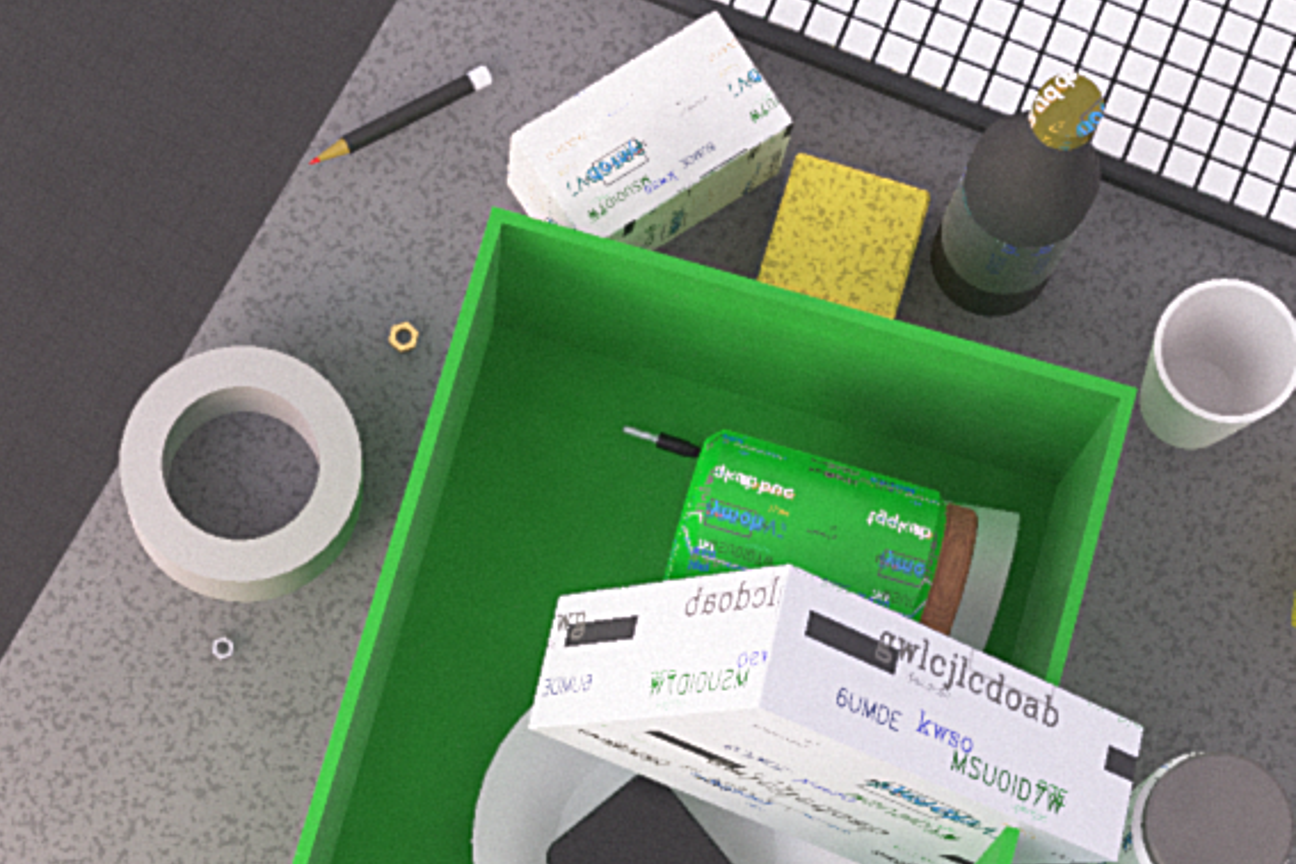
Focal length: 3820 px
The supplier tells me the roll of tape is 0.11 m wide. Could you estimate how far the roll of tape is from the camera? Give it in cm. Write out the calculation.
True size = 11.0 cm, as given
Edge pixels: (122, 474), (362, 474)
Size in the image = 362 − 122 = 240 px
Depth = focal length × true size / size in the image = 3820 × 11.0 / 240 = 175.1 cm
